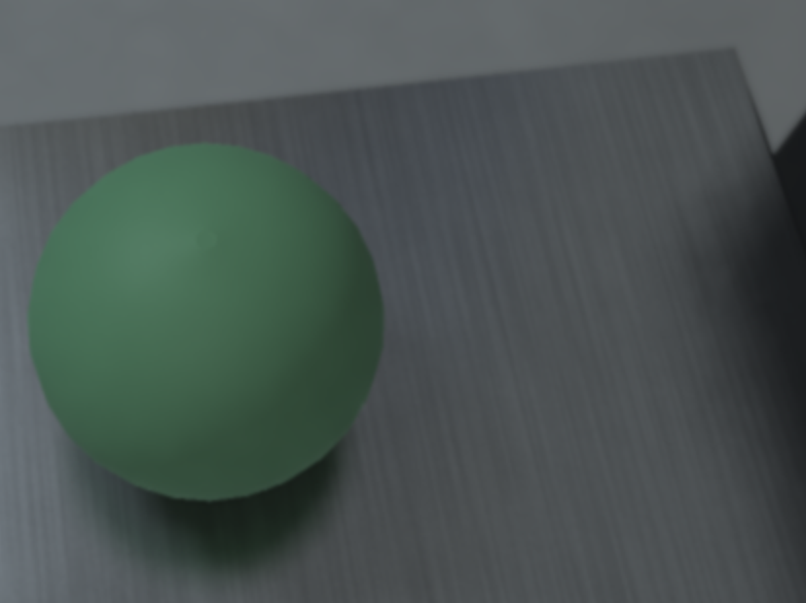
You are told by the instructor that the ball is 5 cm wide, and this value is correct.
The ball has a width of 5 cm.
